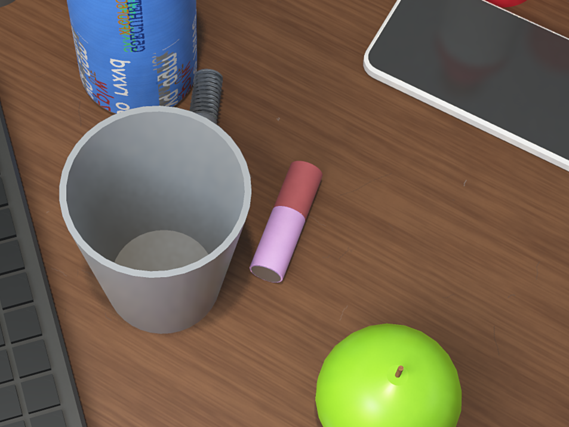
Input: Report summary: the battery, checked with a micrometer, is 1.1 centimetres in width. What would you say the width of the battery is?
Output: 1.1 centimetres
